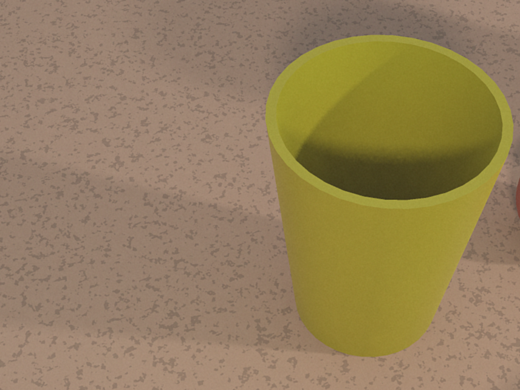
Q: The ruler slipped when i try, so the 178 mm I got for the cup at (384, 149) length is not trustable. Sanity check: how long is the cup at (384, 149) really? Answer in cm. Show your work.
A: Depth ~ 32.0 cm
Endpoints: (300, 317), (426, 41)
Size in the image = sqrt((426 - 300)**2 + (317 - 41)**2) = 303 px
Focal length ~ 1010 px
True size = depth * size in the image / focal length = 32.0 * 303 / 1010 = 9.6 cm
